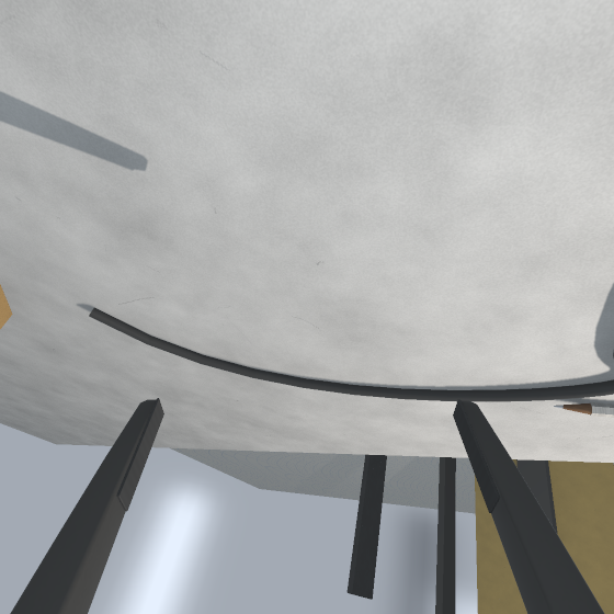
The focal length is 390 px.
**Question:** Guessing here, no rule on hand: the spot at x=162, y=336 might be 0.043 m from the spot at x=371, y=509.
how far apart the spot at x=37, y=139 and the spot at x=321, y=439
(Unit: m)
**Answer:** 0.312 m

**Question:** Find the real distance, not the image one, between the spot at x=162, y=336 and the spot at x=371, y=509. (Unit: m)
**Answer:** 2.654 m

